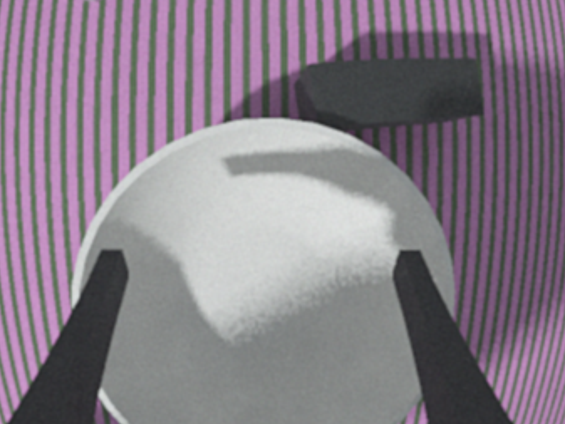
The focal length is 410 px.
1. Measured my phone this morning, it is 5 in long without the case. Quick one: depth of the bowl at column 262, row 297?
8 in
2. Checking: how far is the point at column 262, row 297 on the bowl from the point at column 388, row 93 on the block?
4 in
